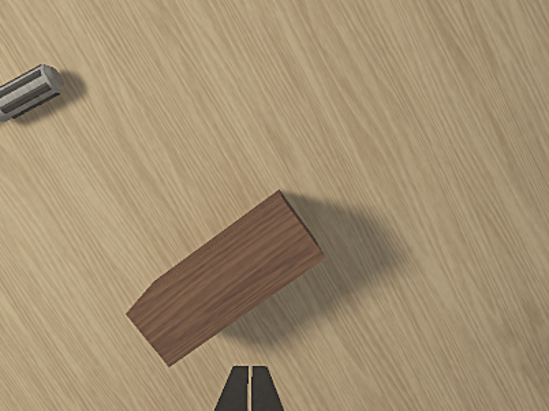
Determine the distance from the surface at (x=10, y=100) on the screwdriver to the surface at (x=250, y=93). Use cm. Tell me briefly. Looks like 14.6cm.
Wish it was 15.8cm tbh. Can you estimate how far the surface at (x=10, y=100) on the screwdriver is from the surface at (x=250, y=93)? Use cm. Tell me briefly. I'd say 14.6cm.
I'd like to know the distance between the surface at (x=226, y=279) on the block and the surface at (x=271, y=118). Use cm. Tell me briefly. 10.9cm
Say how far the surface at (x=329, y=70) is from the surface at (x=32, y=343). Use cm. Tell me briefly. ~27.6cm
